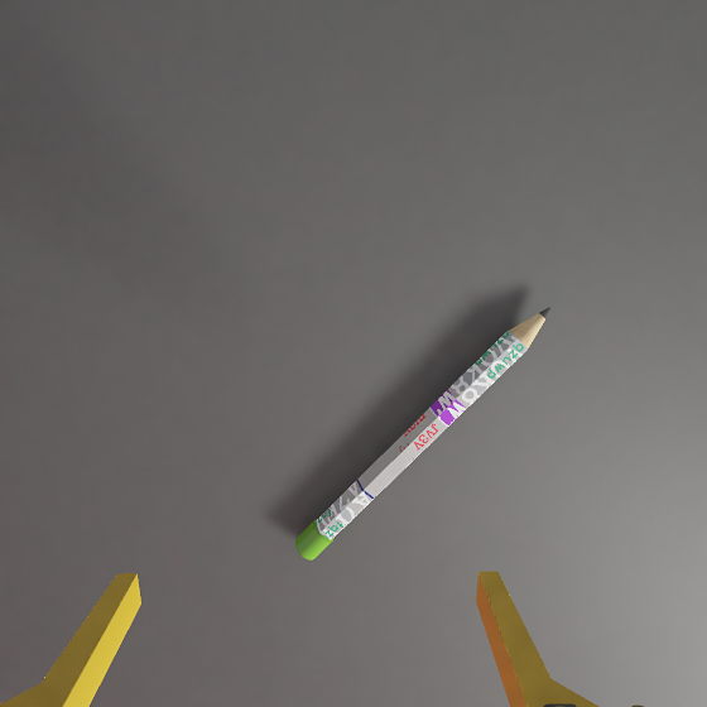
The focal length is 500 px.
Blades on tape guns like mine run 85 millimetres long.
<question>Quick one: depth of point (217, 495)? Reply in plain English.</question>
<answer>Maybe 201 millimetres.</answer>
